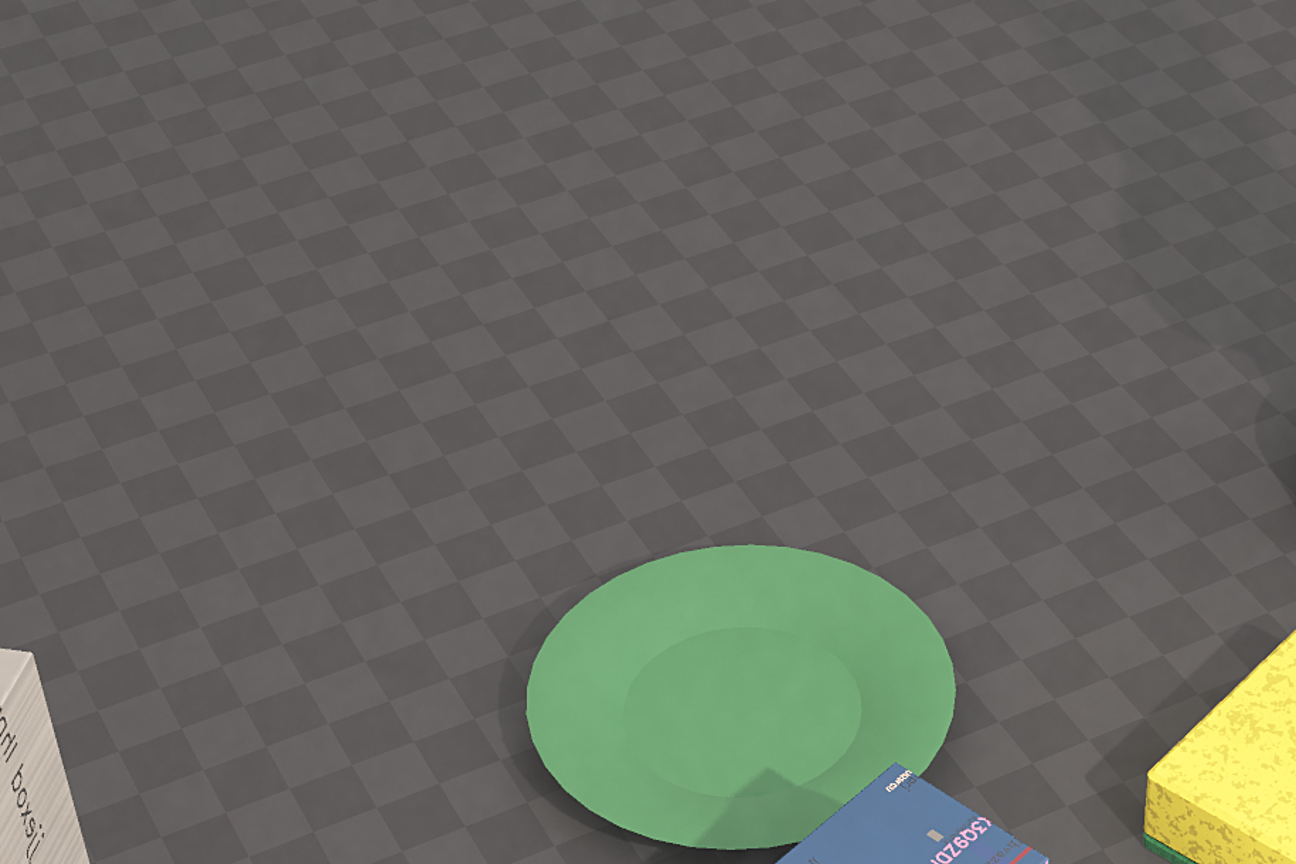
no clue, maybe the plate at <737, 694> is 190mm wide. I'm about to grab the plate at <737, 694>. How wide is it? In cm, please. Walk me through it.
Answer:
Distance ≈ 106.1 cm
Opposite edges: (527, 697), (953, 697)
Size in the image = 953 - 527 = 426 px
Focal length ≈ 3000 px
True size = distance · size in the image / focal length = 106.1 · 426 / 3000 = 15.1 cm
